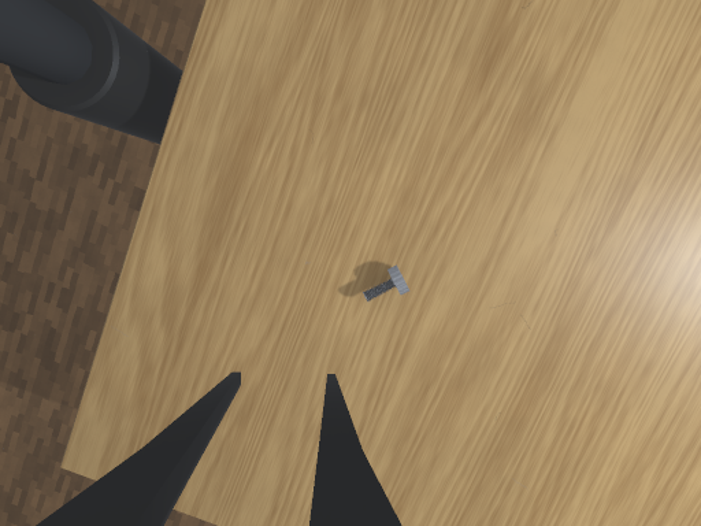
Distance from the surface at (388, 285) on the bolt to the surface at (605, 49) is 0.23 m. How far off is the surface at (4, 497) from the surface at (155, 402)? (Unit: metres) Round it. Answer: 1.31 m
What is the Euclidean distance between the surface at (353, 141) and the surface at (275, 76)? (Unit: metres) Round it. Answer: 0.07 m
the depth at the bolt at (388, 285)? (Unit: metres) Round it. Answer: 0.29 m
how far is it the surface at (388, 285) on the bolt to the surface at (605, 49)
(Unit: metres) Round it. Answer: 0.23 m
